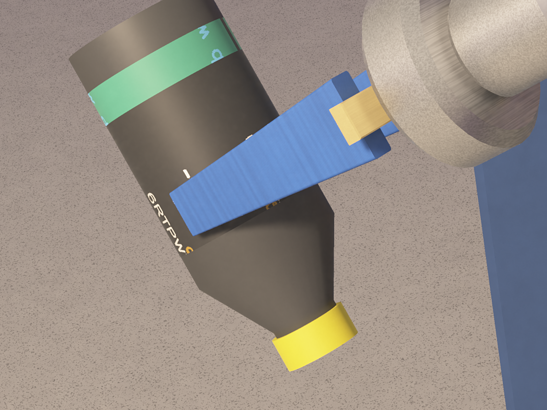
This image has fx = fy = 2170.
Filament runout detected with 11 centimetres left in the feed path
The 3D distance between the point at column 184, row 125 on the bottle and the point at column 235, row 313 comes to 208 centimetres.
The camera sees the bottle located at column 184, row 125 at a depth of 79 centimetres.
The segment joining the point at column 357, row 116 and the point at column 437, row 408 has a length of 188 centimetres.
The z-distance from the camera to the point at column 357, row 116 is 72 centimetres.
